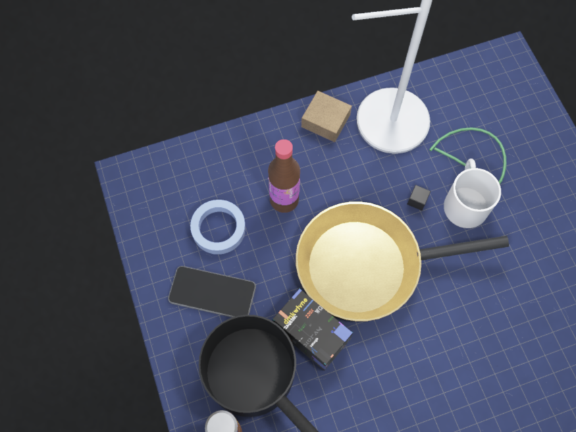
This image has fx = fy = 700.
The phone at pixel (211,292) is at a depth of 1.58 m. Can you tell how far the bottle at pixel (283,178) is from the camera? 1.5 m
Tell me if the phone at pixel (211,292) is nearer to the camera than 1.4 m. no
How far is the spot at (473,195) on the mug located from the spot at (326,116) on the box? 0.4 m
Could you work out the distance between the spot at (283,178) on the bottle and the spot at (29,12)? 2.26 m
